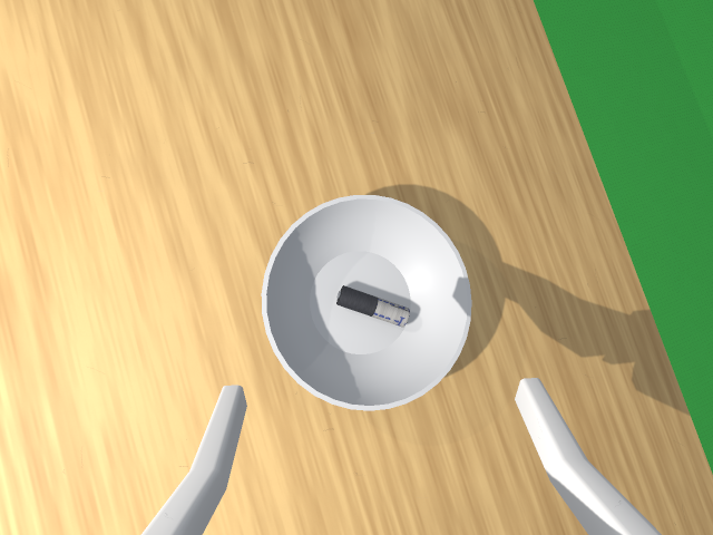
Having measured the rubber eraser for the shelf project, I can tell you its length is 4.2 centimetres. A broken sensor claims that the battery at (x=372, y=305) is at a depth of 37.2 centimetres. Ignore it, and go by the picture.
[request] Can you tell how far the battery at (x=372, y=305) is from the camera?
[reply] Around 27.7 centimetres.
